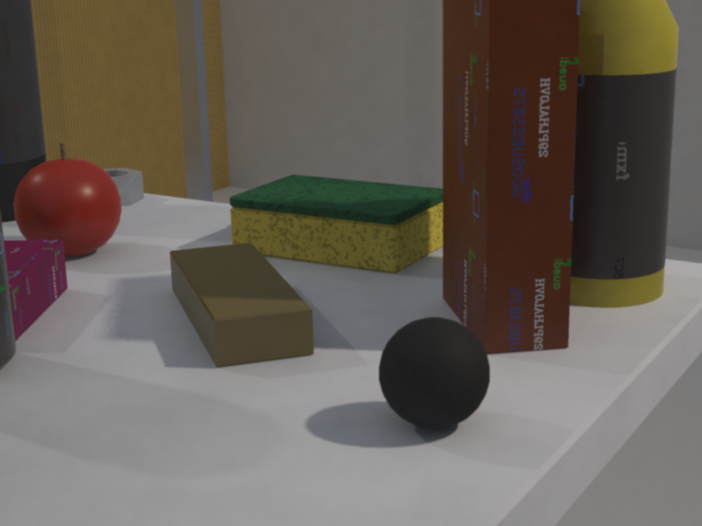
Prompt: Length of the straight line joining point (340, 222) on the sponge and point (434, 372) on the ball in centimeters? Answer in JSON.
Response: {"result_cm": 24.1}

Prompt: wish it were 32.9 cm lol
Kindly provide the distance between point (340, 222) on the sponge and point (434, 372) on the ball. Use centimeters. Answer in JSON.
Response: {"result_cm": 24.1}

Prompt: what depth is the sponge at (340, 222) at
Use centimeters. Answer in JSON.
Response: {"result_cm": 64.4}

